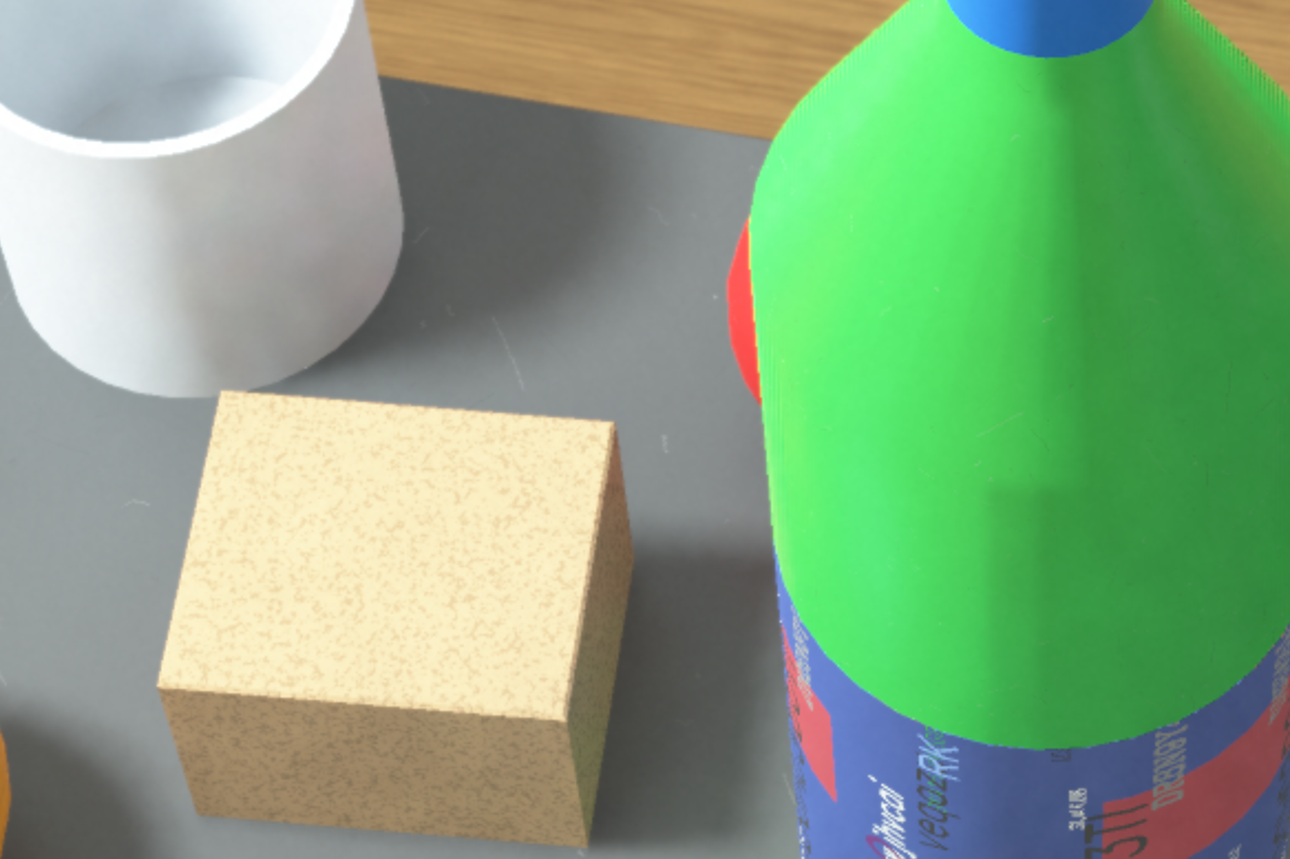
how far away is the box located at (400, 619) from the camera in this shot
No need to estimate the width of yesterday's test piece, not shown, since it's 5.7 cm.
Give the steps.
Physical span ≈ 8.3 cm
Edges: (178, 599), (618, 636)
Span in pixels = √((618 - 178)² + (636 - 599)²) = 442 px
Focal length ≈ 4850 px
Depth = focal length × physical span / span in pixels = 4850 × 8.3 / 442 = 91.1 cm
